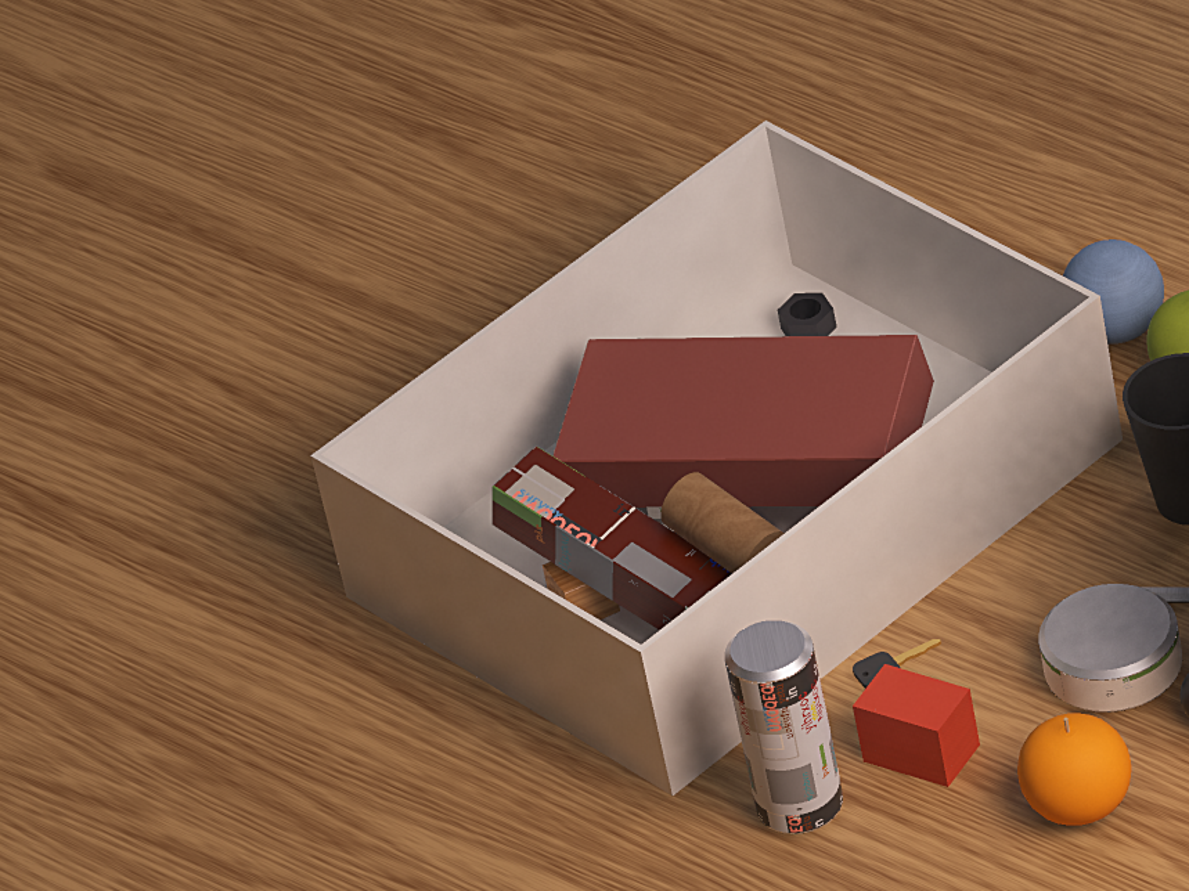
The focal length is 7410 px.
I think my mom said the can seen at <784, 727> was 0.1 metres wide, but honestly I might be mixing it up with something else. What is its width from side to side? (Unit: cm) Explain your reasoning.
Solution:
Depth ~ 440.0 cm
Endpoints: (741, 735), (826, 718)
Size in the image = sqrt((826 - 741)**2 + (735 - 718)**2) = 87 px
True size = depth * size in the image / focal length = 440.0 * 87 / 7410 = 5.2 cm
